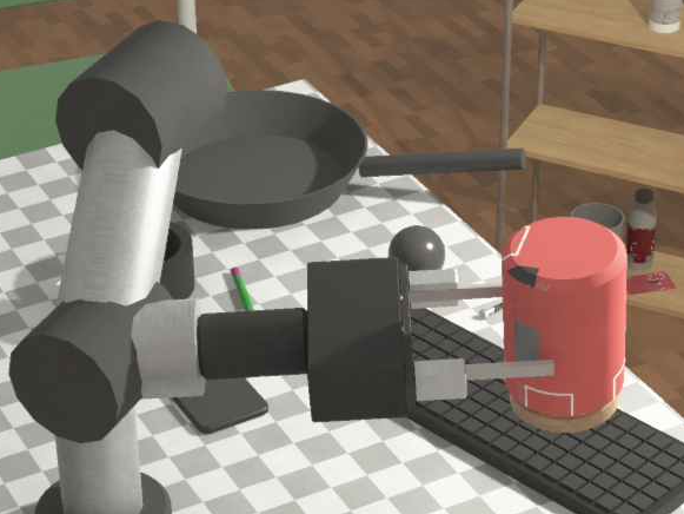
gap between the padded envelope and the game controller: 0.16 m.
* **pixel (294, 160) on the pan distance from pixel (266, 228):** 0.13 m
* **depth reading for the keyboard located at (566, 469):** 1.8 m
